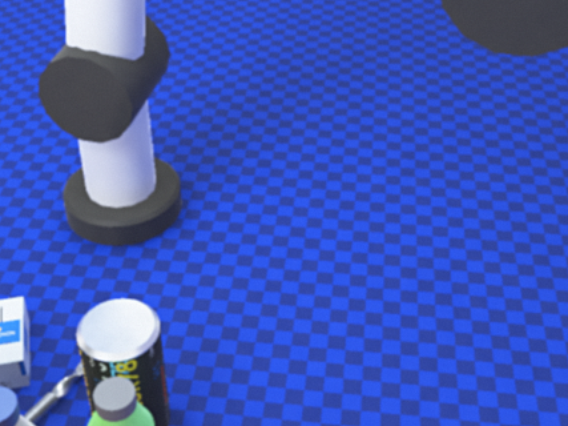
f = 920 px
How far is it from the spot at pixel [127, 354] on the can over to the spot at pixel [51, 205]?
around 0.375 m

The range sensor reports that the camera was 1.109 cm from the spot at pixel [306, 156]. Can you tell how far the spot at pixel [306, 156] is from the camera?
Roughly 1.109 m. The 1.109 cm figure must have the wrong number or unit.

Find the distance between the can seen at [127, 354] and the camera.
around 0.712 m

